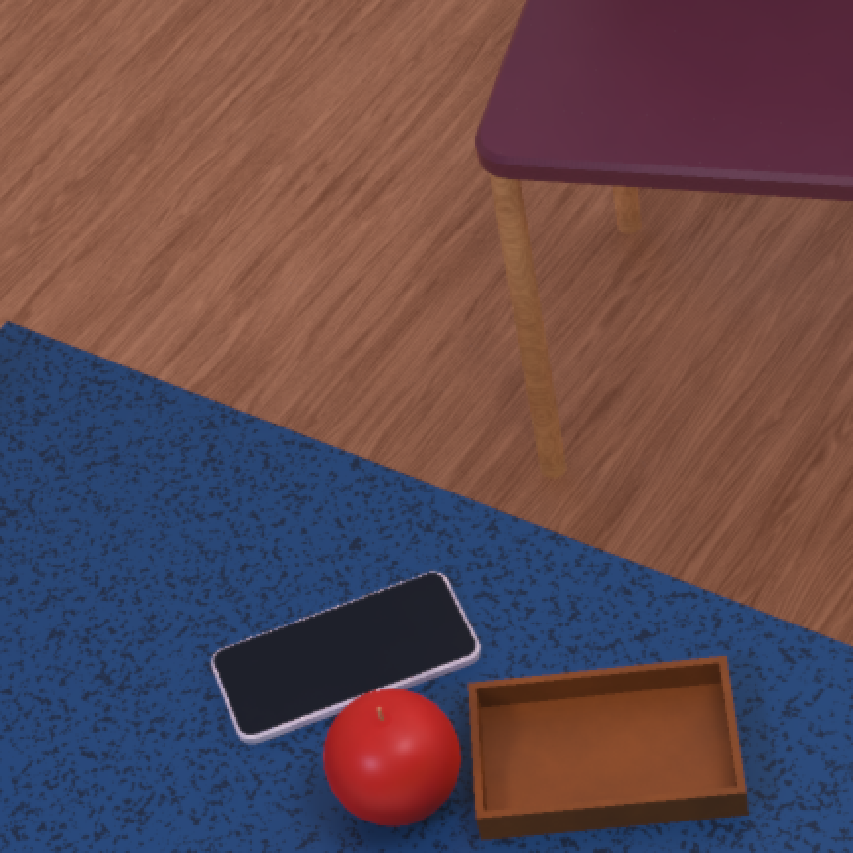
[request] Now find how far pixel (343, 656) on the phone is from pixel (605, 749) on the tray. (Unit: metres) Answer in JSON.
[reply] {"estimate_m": 0.18}
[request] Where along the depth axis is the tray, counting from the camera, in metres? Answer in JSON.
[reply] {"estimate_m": 1.58}
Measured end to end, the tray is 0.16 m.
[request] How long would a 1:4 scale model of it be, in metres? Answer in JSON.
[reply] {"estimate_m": 0.04}
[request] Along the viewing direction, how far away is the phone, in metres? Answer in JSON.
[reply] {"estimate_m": 1.7}
